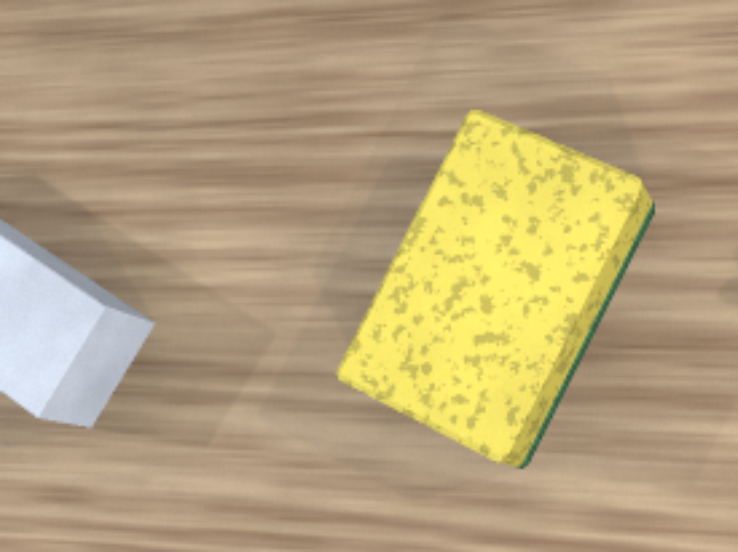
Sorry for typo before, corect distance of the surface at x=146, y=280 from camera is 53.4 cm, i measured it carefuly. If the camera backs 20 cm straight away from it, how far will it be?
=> 73.4 cm
